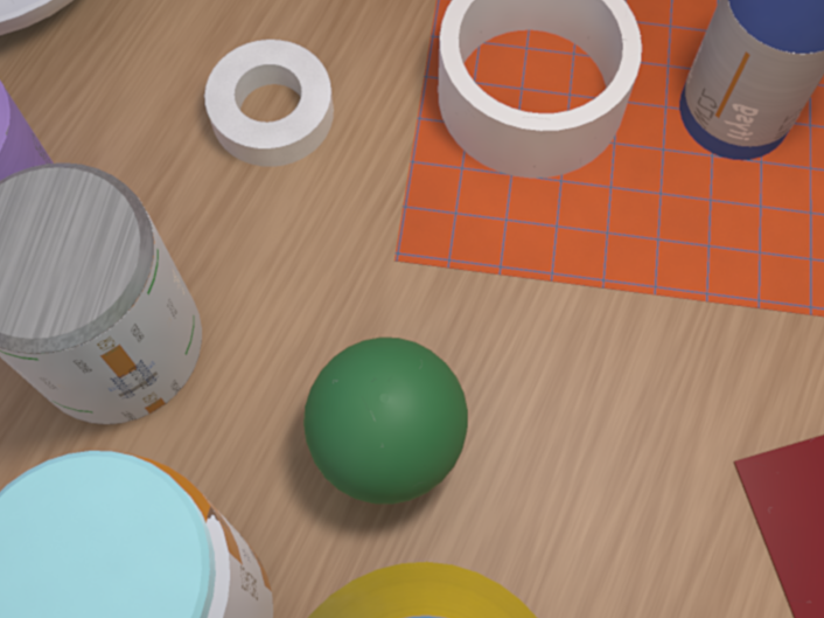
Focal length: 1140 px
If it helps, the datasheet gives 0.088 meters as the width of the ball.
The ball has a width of 0.088 meters.
